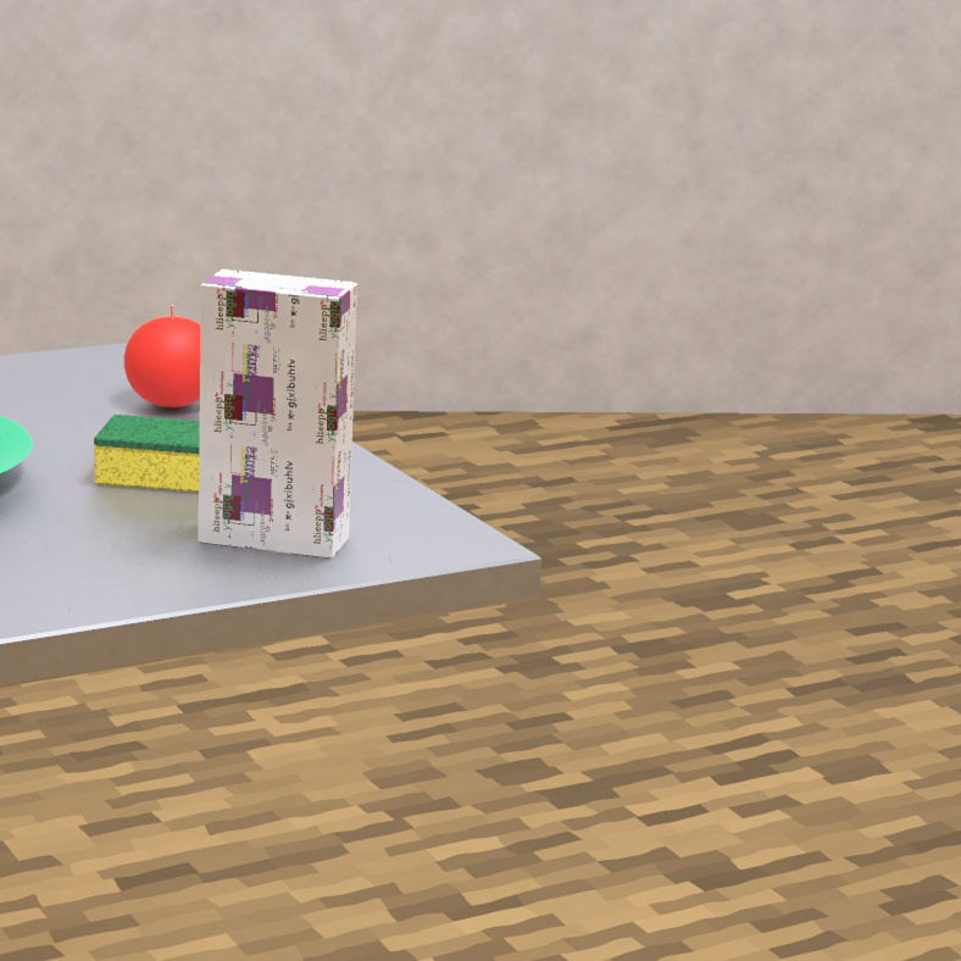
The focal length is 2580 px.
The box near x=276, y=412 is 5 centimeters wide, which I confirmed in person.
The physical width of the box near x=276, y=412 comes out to 5 centimeters.
